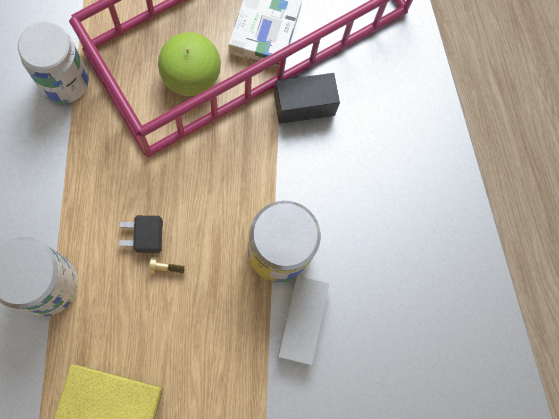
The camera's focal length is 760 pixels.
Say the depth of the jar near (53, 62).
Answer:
81.3 cm
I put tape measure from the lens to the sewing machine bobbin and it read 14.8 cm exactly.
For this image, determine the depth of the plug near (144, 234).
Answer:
86.6 cm
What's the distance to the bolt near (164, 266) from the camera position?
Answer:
86.6 cm
